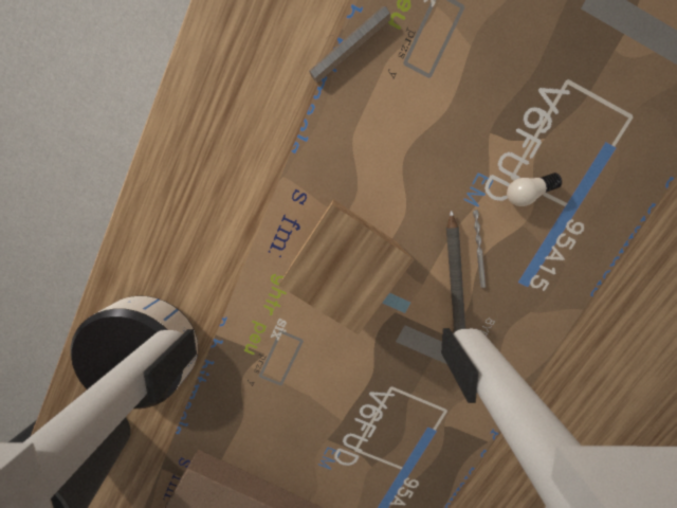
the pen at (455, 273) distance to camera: 244mm
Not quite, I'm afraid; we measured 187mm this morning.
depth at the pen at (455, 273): 187mm
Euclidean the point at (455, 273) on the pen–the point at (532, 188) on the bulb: 61mm
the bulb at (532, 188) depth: 167mm
